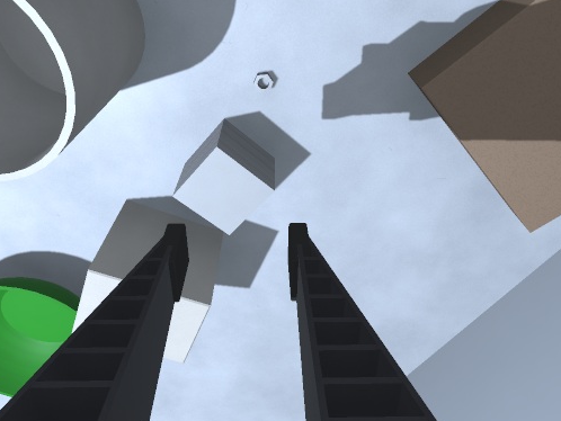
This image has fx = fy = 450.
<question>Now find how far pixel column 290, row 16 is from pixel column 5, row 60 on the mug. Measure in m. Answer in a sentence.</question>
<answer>The segment joining pixel column 5, row 60 on the mug and pixel column 290, row 16 has a length of 0.152 meters.</answer>
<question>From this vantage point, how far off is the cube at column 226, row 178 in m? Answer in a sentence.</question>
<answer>The cube at column 226, row 178 is at a depth of 0.236 meters.</answer>
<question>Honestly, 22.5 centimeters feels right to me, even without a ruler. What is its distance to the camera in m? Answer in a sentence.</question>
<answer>The camera is separated from the cube at column 226, row 178 by 0.236 meters.</answer>
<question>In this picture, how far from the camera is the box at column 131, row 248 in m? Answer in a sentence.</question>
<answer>The box at column 131, row 248 has a depth from the camera of 0.255 meters.</answer>
